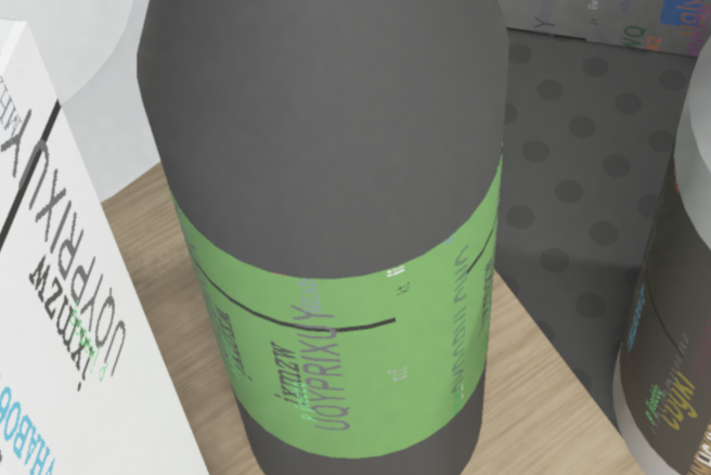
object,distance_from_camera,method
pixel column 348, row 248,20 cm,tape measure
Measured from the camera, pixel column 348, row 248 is 20 cm away.
